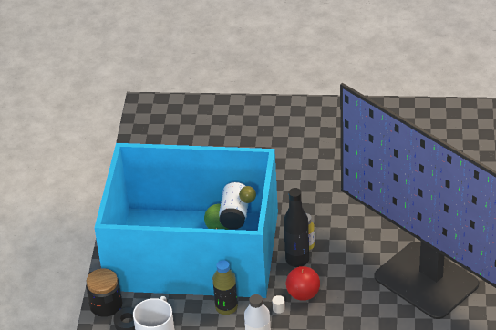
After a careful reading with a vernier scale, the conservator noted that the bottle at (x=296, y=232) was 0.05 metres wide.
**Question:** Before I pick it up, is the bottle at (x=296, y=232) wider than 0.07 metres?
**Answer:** No

